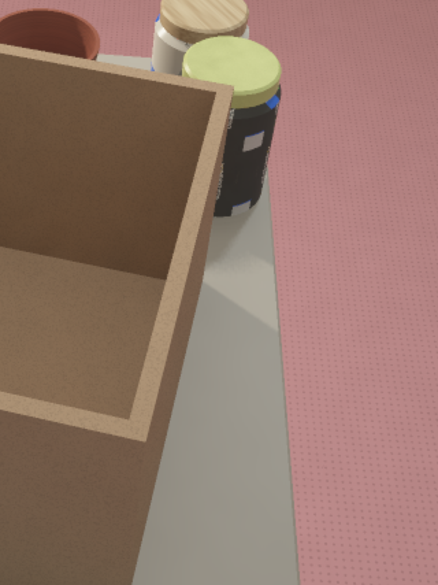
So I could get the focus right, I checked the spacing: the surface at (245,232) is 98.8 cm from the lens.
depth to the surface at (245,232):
98.8 cm
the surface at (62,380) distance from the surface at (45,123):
20 cm
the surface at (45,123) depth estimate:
82.5 cm
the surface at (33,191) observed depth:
87.9 cm
